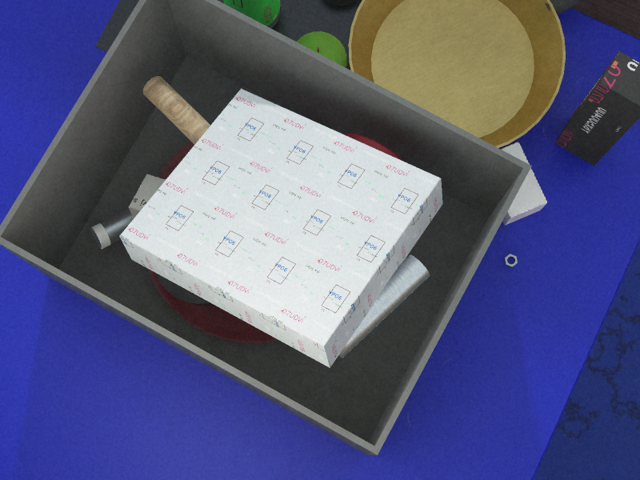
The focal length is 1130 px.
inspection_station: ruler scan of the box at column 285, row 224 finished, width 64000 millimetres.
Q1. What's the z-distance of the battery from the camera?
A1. Roughly 1207 millimetres.

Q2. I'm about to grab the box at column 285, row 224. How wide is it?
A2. 64000 millimetres can't be right. It looks like about 230 millimetres.

